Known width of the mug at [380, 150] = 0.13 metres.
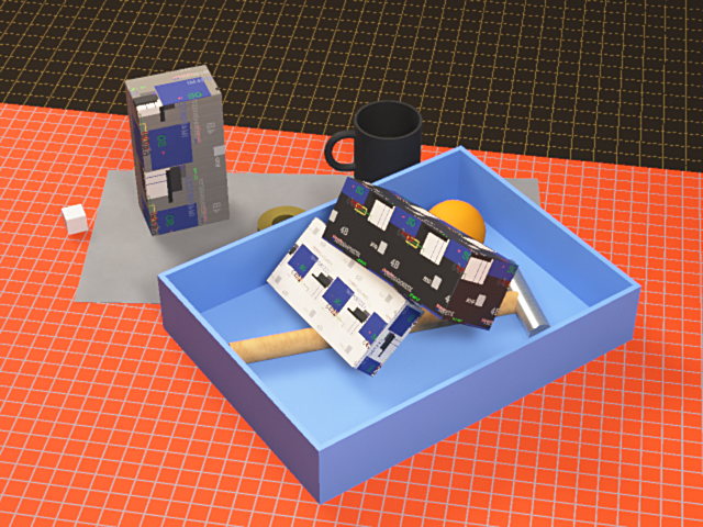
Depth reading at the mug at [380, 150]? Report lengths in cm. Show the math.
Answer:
True size = 13.0 cm (from the question)
Opposite edges: (326, 162), (421, 121)
Apparent size = √((421 - 326)² + (162 - 121)²) = 103 px
Focal length ≈ 1490 px
Depth = focal length · true size / apparent size = 1490 · 13.0 / 103 = 188.1 cm
